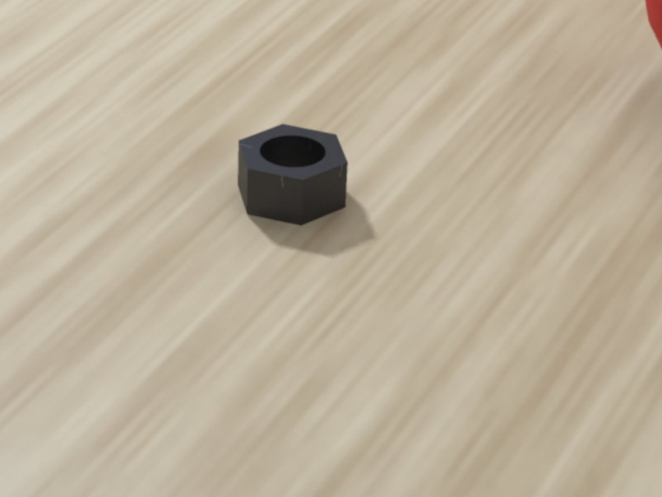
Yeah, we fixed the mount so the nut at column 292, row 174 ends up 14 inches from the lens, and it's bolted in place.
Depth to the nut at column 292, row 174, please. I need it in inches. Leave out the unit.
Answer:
14
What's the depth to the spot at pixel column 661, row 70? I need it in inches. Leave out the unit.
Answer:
16.4
